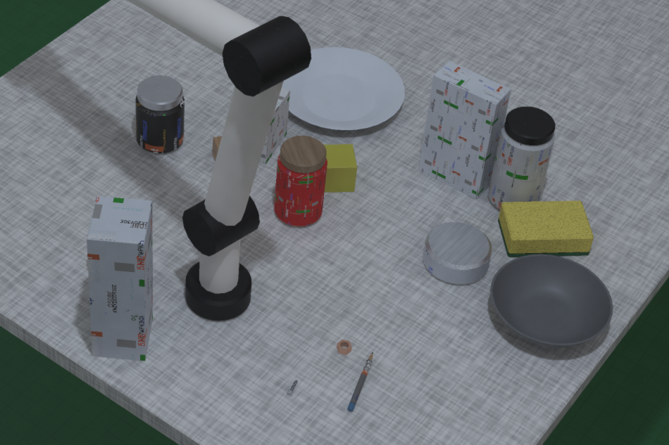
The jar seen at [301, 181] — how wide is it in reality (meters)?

My estimate is 0.06 meters.

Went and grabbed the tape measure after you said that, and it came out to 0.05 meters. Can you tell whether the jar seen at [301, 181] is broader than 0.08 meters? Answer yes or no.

No

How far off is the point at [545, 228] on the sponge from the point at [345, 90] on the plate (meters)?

Straight line: 0.31 meters.

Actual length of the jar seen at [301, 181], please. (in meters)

It's 0.1 meters long.

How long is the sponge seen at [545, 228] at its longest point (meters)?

0.09 meters end to end.

